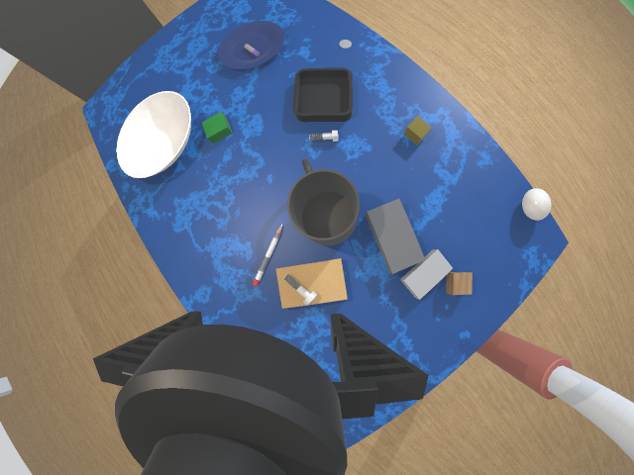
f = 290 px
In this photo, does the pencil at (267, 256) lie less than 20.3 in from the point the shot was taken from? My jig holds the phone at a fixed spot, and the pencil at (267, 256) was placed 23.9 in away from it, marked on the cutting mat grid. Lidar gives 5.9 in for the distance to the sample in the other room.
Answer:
No
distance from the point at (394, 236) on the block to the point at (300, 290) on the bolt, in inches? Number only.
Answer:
8.4
